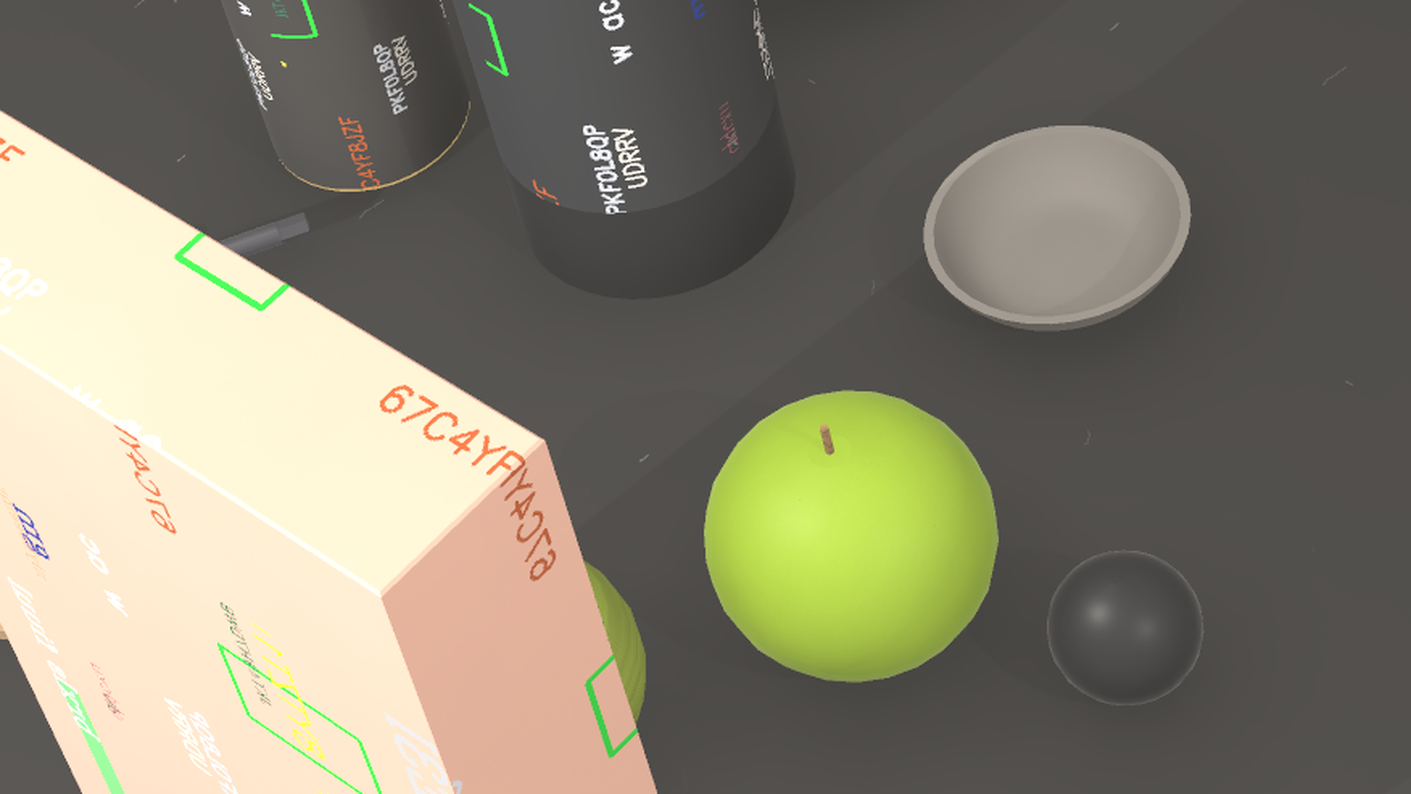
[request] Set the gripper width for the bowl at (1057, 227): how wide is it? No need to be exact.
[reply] ~8 centimetres
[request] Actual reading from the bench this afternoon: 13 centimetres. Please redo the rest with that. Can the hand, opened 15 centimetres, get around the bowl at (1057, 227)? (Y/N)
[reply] Y
